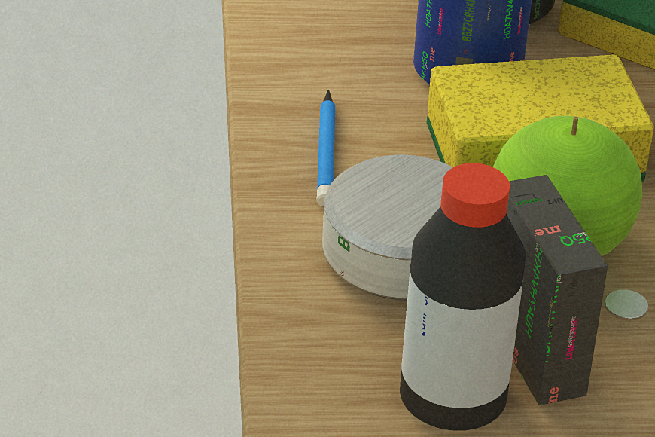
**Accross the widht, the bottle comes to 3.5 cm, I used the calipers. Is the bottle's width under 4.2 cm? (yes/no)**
yes

